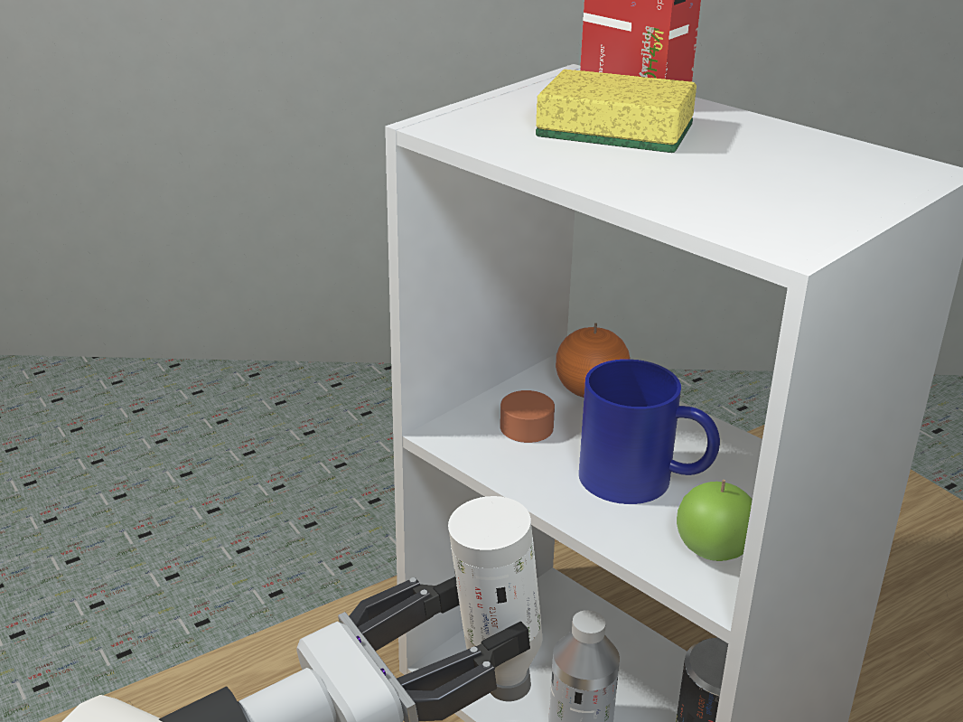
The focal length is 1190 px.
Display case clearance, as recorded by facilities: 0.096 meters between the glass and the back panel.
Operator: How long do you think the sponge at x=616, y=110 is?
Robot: 0.116 meters
